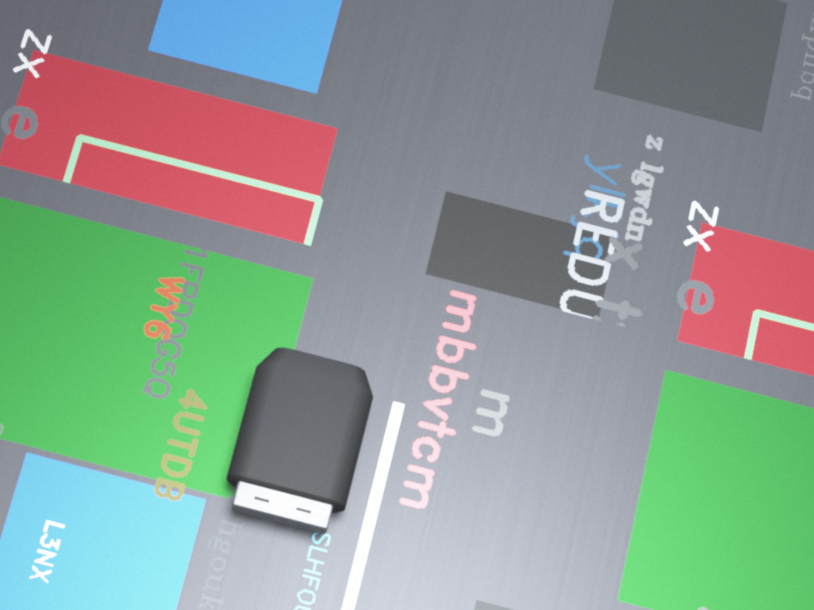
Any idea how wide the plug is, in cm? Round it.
~3 cm
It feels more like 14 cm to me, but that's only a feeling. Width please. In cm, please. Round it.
~3 cm
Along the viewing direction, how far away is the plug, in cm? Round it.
~55 cm
